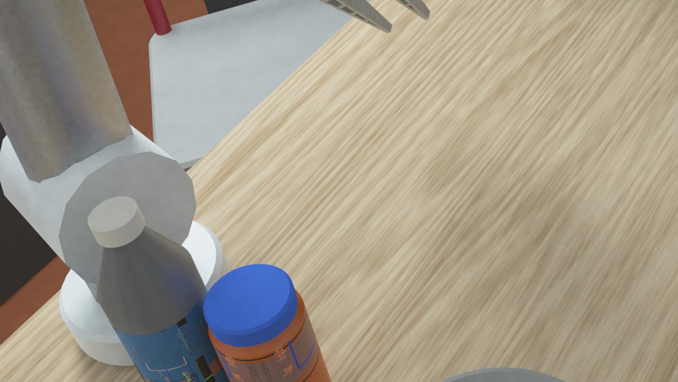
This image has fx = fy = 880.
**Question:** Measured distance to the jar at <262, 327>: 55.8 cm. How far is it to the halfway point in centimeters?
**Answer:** 27.9 cm

